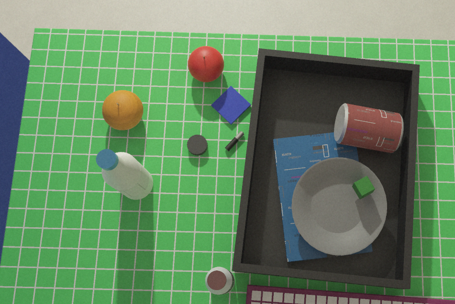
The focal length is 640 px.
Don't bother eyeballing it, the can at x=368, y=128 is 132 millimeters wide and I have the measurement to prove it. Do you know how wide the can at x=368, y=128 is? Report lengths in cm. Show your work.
True span: about 13.2 cm, as given
There's nothing to calculate: the width is 13.2 cm.
